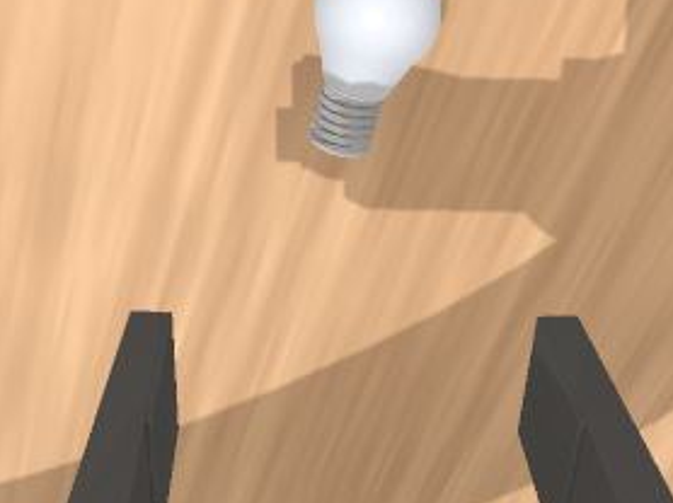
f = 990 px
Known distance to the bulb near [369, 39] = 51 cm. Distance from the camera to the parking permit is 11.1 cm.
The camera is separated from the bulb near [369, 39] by 51 cm.
